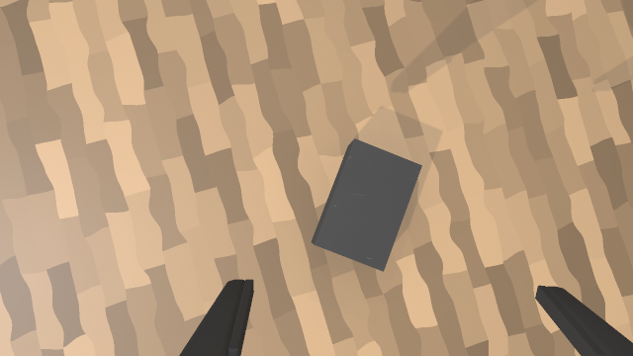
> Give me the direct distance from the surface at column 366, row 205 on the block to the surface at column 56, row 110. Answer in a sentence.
My estimate is 14.7 centimeters.
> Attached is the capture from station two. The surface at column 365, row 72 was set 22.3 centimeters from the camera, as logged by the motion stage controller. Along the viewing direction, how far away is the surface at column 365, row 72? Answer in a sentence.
It's 22.3 centimeters away.
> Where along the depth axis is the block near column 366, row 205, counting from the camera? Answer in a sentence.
That's 19.7 centimeters.
